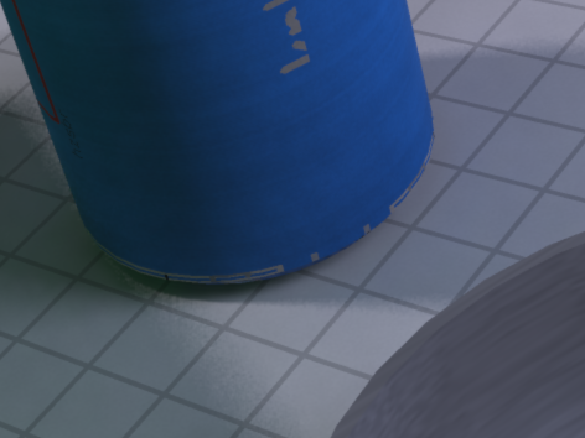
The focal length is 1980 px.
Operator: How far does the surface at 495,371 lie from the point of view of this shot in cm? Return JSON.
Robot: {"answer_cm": 35.9}
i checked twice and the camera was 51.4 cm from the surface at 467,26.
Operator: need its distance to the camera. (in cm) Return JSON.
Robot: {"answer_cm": 51.4}
